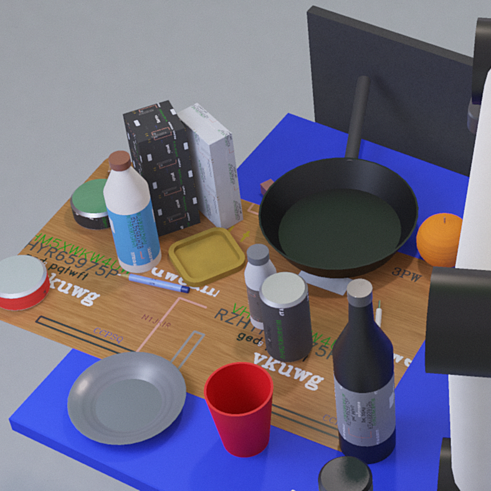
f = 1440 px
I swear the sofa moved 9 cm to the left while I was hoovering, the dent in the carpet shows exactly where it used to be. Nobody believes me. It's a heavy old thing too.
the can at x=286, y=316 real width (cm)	6
